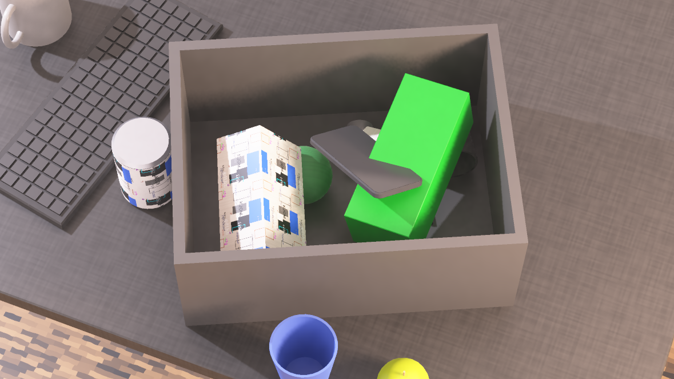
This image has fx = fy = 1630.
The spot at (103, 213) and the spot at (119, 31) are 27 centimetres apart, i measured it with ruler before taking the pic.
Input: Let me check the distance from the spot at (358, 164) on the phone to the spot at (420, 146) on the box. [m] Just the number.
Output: 0.08
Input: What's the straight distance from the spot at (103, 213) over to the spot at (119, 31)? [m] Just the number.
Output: 0.27
